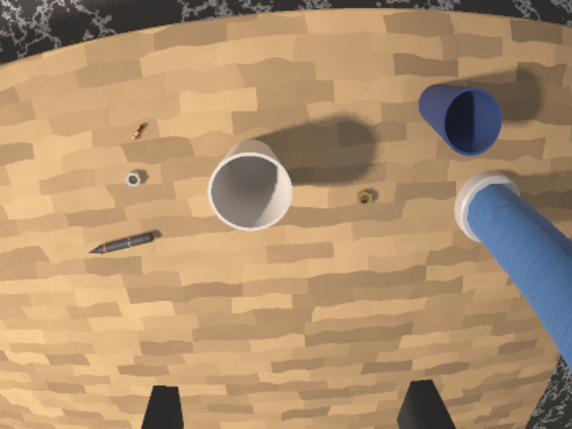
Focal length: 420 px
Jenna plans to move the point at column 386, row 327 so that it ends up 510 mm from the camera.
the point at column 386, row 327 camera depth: 571 mm
